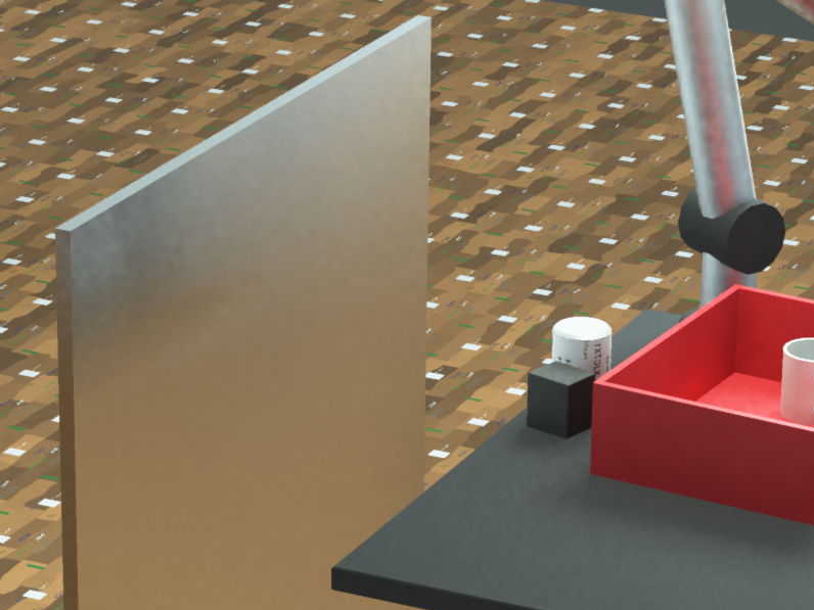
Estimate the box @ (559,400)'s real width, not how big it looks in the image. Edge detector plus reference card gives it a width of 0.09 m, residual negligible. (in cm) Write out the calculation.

Real span = 9.0 cm (given)
There's nothing to calculate: the width is 9.0 cm.
